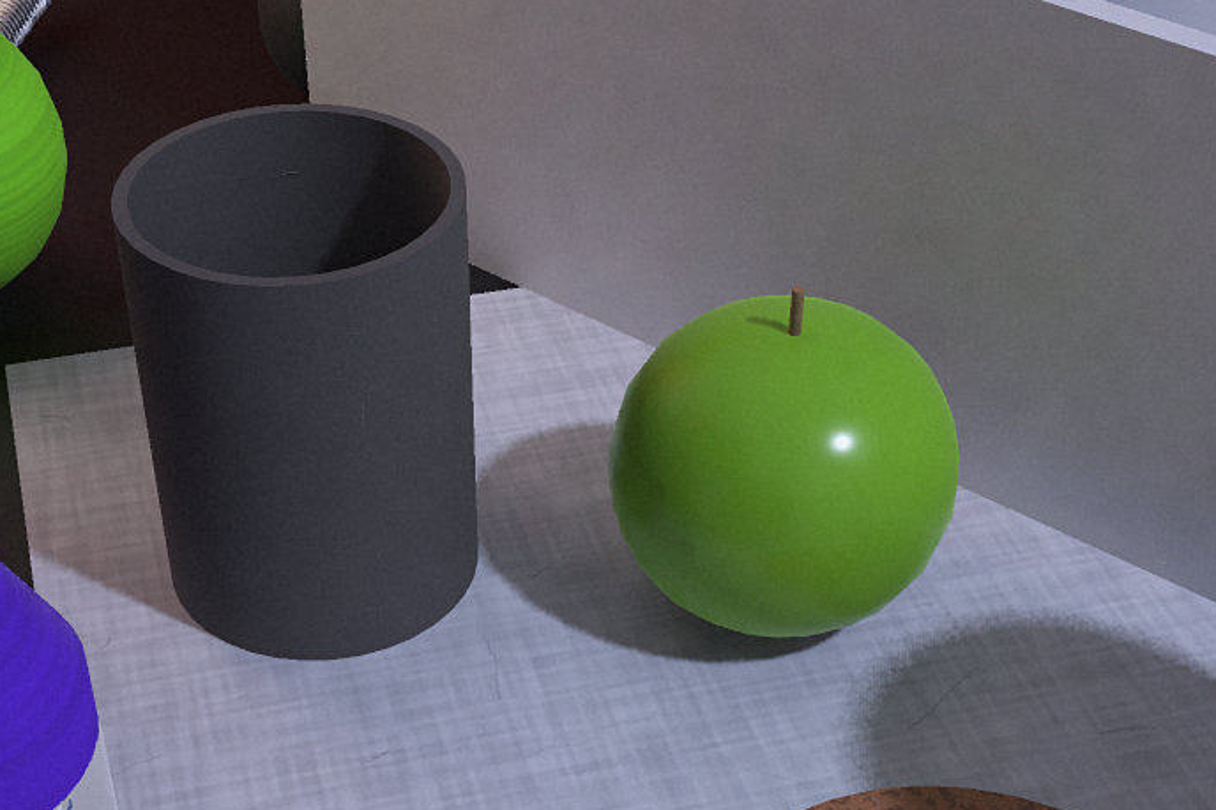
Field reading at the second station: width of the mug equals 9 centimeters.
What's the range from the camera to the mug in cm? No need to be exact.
54 centimeters
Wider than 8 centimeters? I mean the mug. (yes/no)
yes
